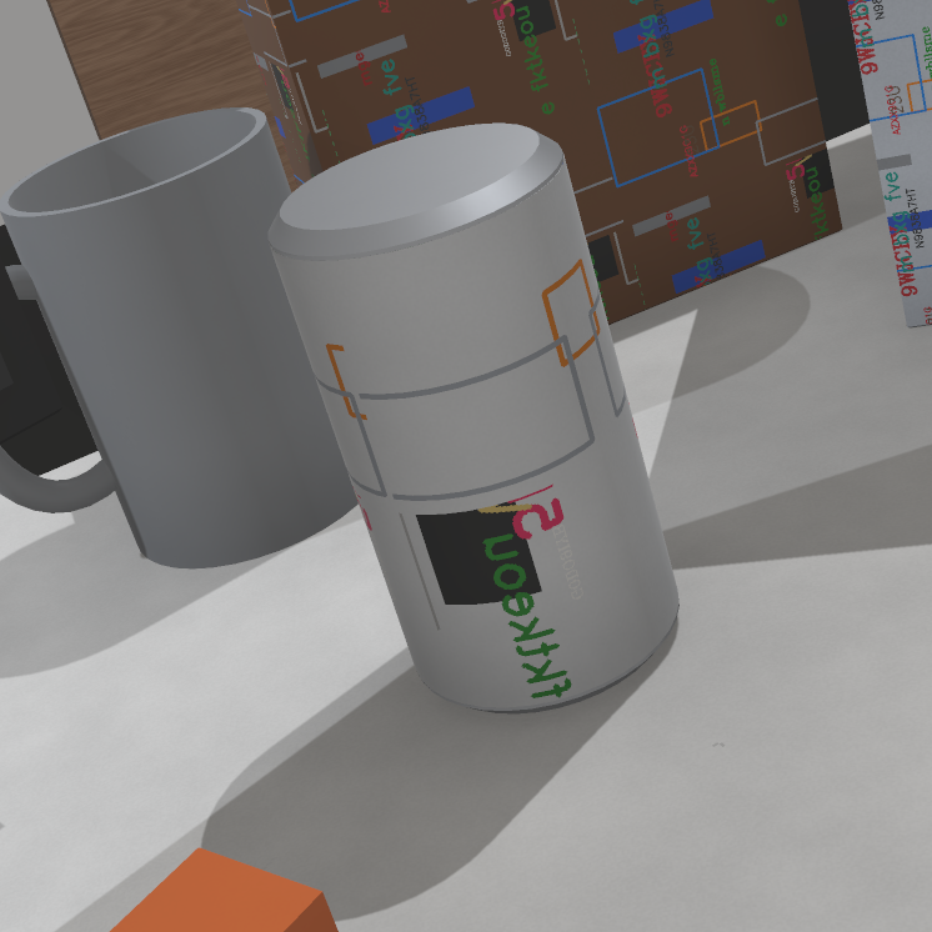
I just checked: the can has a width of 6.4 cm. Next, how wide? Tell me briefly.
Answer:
6.4 cm
